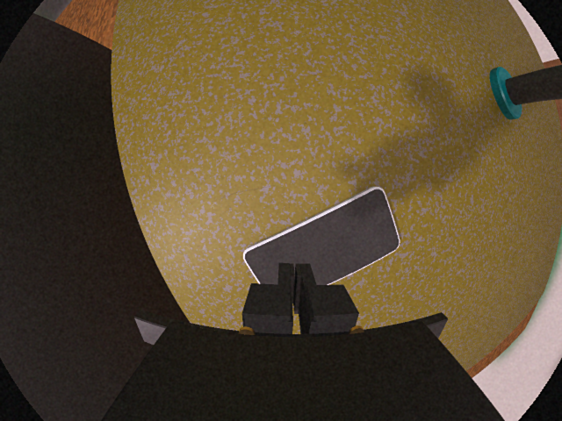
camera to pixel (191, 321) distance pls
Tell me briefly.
The camera is 22.4 cm from pixel (191, 321).
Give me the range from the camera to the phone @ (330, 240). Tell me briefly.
I'd estimate 18.1 cm.
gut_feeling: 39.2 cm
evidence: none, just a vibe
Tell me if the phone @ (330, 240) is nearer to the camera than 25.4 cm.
Yes
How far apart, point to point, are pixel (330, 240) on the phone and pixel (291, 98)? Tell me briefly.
Roughly 13.9 cm in a straight line.
